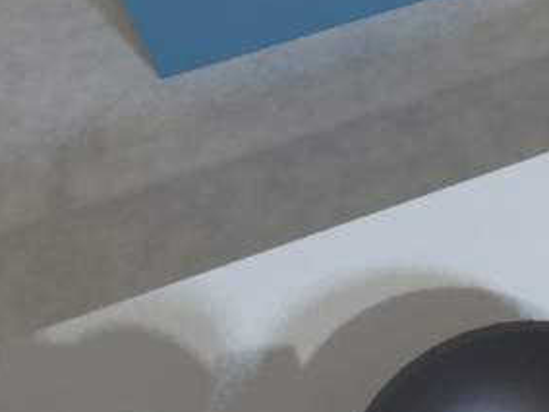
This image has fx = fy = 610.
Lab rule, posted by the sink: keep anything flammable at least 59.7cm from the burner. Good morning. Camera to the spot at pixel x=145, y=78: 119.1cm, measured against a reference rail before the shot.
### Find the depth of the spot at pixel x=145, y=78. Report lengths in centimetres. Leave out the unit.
119.1

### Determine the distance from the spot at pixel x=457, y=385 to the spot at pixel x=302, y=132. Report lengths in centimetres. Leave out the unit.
88.6

